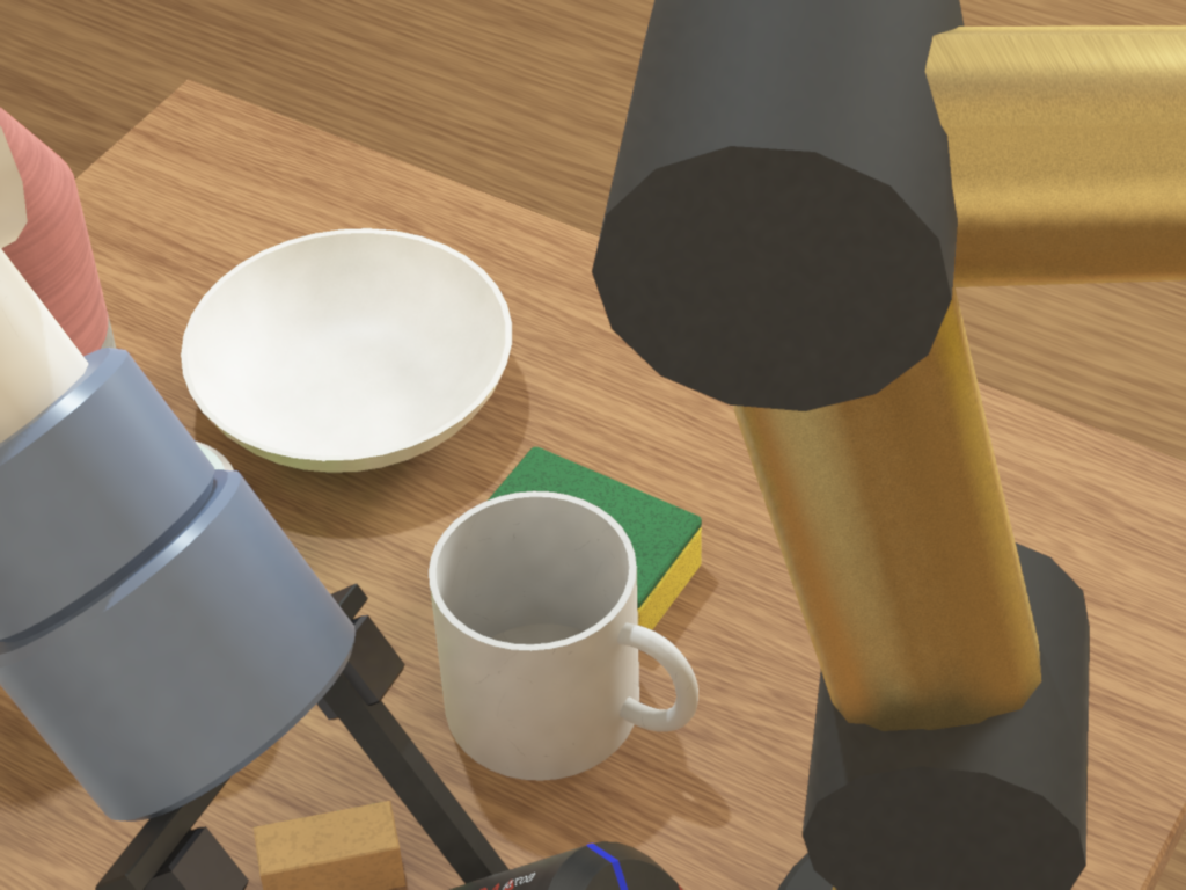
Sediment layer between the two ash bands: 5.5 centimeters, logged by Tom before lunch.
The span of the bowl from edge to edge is 16.8 centimeters.
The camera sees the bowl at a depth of 127.4 centimeters.
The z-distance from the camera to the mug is 112.6 centimeters.
